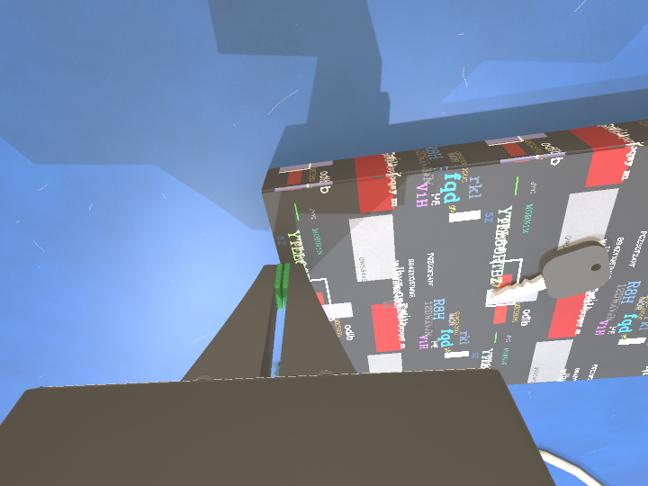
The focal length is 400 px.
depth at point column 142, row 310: 232mm
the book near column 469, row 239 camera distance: 172mm
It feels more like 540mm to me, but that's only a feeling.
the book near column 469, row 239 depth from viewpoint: 172mm
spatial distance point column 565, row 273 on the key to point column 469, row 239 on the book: 47mm
